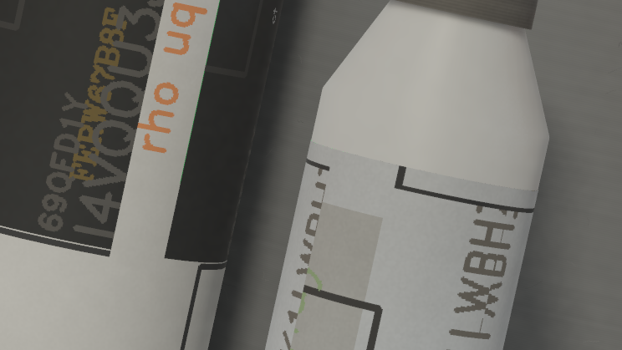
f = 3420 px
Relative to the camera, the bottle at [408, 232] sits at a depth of 66 centimeters.
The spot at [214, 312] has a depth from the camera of 73.8 centimeters.
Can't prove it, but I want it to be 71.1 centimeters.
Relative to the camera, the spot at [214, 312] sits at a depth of 73.8 centimeters.
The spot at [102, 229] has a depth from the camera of 70.6 centimeters.
